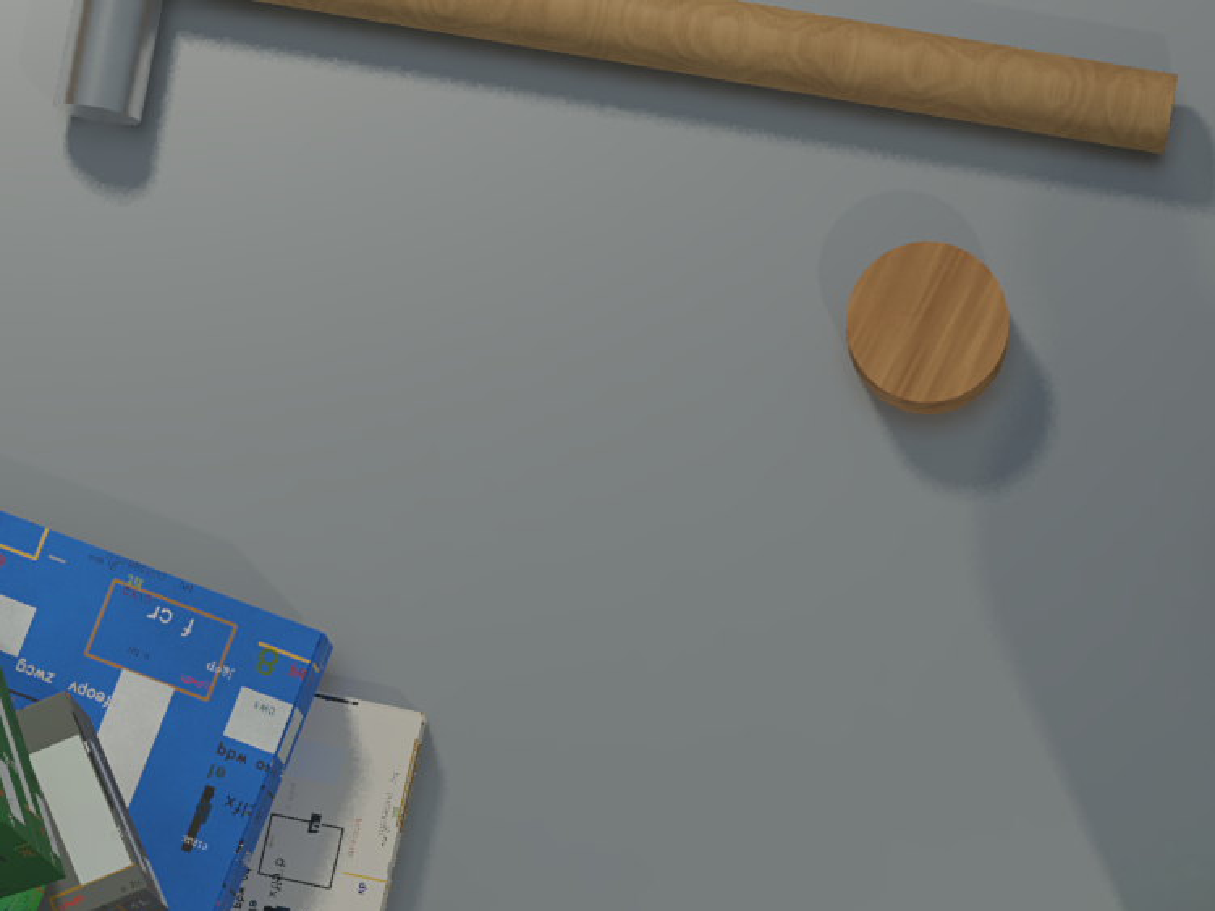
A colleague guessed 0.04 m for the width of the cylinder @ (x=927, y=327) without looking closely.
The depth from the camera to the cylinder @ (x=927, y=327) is 2.63 m.
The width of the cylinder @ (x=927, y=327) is 0.05 m.
